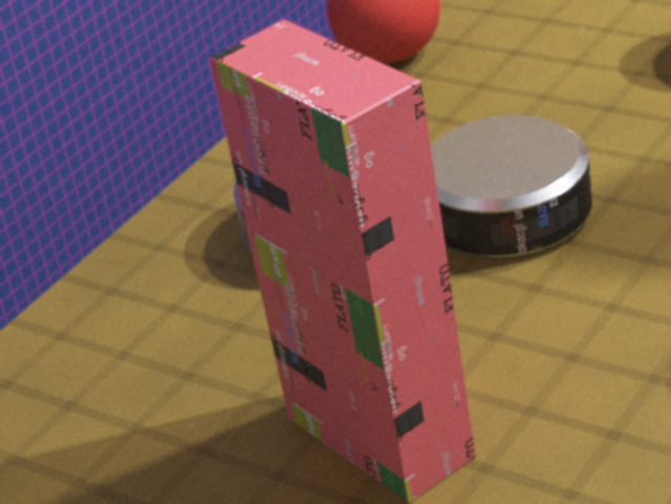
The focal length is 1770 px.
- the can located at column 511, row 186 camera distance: 33.5 inches
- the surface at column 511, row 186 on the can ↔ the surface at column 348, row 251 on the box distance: 7.9 inches
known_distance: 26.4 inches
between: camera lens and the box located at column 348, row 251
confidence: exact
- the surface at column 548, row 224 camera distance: 33.6 inches
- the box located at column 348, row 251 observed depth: 26.4 inches
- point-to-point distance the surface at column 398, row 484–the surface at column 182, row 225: 10 inches
